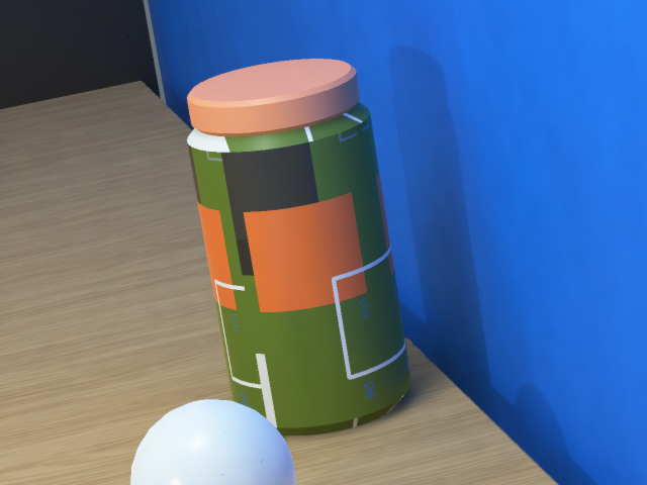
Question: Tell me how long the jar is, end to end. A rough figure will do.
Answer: Roughly 16cm.

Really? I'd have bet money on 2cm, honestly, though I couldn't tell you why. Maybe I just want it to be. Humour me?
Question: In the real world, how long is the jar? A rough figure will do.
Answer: Roughly 16cm at its longest.

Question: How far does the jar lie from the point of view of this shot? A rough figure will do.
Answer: 101cm.

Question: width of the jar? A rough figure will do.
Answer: roughly 8cm

